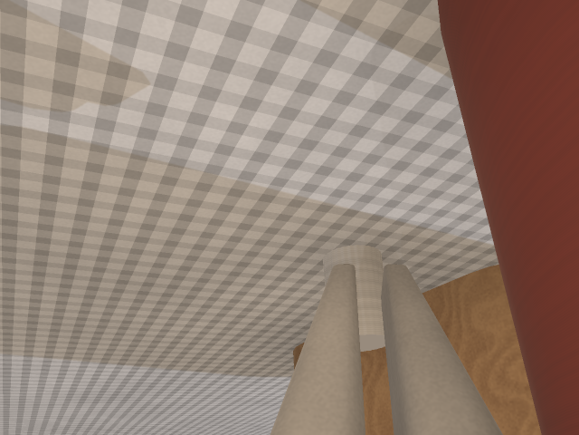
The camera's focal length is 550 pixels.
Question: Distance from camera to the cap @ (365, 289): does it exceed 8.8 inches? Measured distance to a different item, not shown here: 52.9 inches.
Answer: No

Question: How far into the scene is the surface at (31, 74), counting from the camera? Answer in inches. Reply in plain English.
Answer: The depth is 4 inches.

